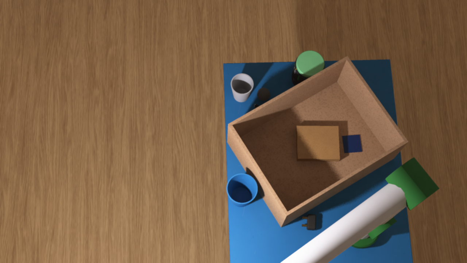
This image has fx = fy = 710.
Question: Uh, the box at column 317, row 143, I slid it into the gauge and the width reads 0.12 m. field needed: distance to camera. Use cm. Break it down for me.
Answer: Actual size = 12.0 cm (given)
Edge pixels: (296, 143), (339, 143)
Size in the image = 339 - 296 = 43 px
Distance = focal length × actual size / size in the image = 710 × 12.0 / 43 = 198.1 cm
